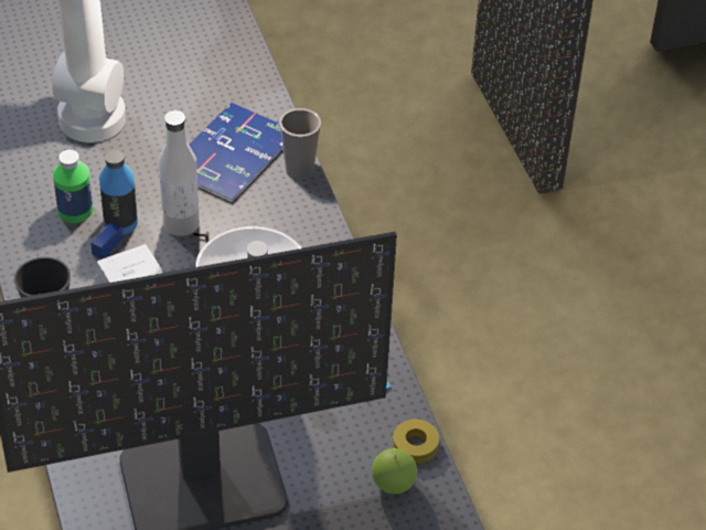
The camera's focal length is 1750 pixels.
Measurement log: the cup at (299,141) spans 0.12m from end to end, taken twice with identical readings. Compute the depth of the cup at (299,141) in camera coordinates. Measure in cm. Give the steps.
True span = 12.0 cm (your figure)
Edge pixels: (300, 108), (300, 179)
Apparent span = 179 − 108 = 71 px
Depth = focal length × true span / apparent span = 1750 × 12.0 / 71 = 295.8 cm
